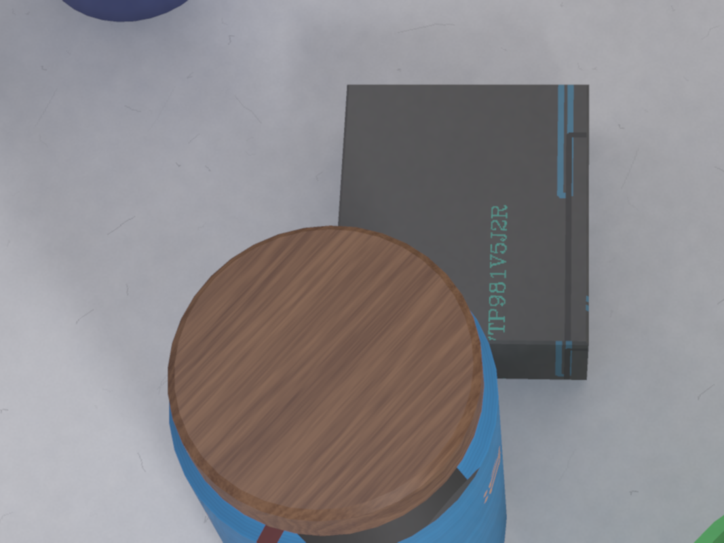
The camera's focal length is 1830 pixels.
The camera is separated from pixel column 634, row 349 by 21 inches.
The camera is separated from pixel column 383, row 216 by 21 inches.
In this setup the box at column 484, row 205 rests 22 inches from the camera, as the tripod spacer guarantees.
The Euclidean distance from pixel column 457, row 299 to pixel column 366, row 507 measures 2 inches.
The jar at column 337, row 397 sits 17 inches from the camera.
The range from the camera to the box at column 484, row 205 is 22 inches.
